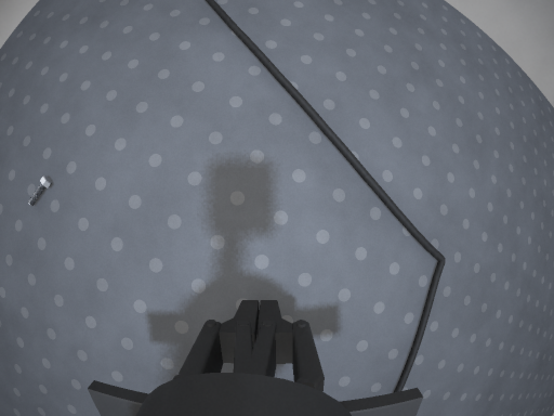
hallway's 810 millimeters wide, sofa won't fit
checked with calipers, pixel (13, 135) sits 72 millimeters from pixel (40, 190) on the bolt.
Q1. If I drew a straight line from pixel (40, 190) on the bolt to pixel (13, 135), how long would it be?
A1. 72 millimeters

